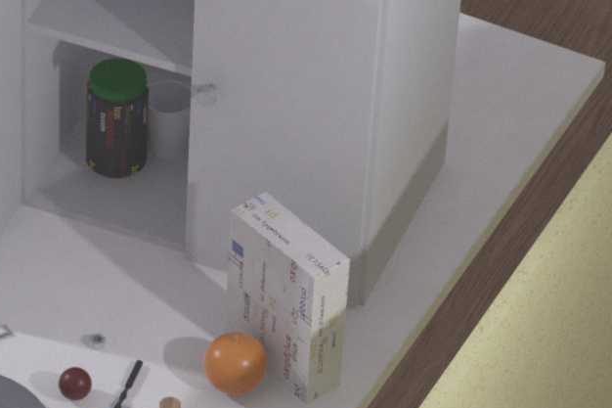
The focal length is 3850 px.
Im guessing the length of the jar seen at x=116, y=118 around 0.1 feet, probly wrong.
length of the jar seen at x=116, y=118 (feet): 0.5
